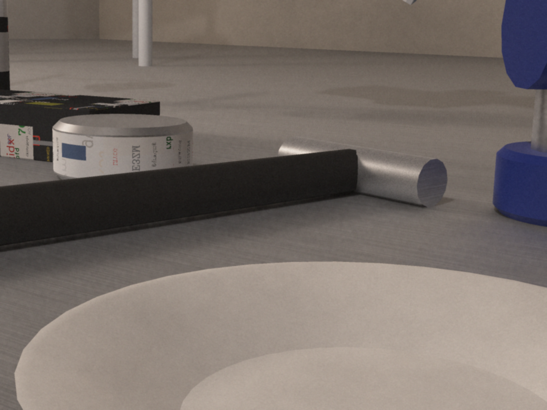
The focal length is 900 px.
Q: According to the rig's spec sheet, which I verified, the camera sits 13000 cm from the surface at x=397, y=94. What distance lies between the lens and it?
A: That 13000 cm doesn't fit this picture. I'd estimate 129.6 cm.
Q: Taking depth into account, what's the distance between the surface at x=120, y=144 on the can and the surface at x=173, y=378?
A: Roughly 30.1 cm.
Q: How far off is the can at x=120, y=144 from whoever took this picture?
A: Close to 51.6 cm.
